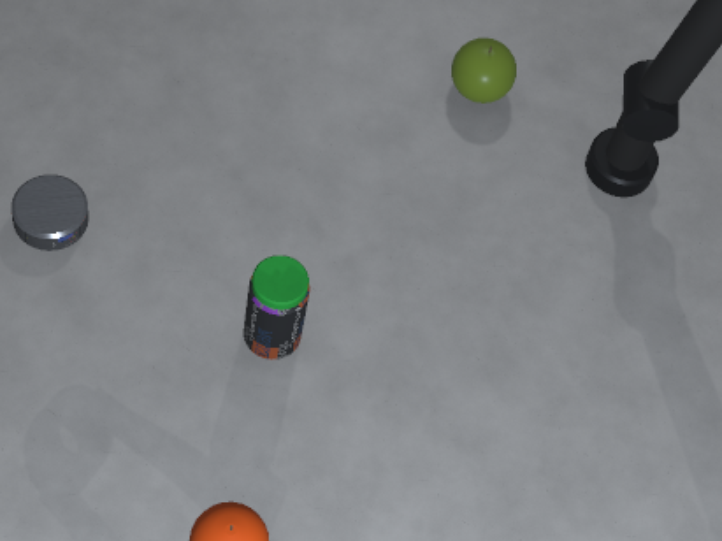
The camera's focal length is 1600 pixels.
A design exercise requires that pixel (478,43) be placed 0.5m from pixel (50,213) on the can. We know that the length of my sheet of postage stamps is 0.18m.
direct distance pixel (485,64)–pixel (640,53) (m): 0.25
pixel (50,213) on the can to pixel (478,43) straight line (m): 0.56
